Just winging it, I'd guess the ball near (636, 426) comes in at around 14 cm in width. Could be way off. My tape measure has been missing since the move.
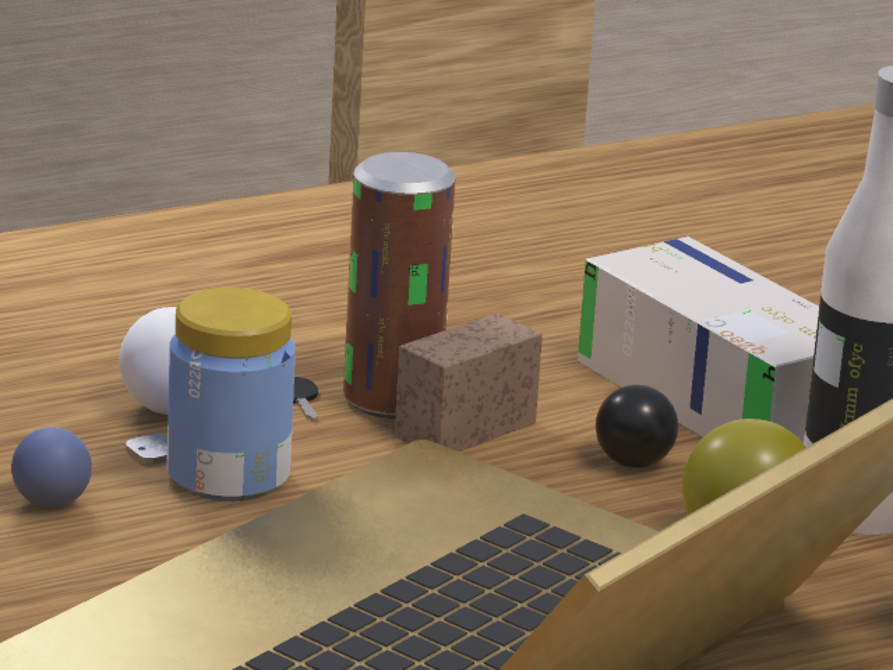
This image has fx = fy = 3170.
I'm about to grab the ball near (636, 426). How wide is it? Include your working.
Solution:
Distance ≈ 162.1 cm
Edge pixels: (596, 426), (677, 426)
Size in pixels = 677 − 596 = 81 px
True size = distance × size in pixels ÷ focal length = 162.1 × 81 ÷ 3170 = 4.1 cm
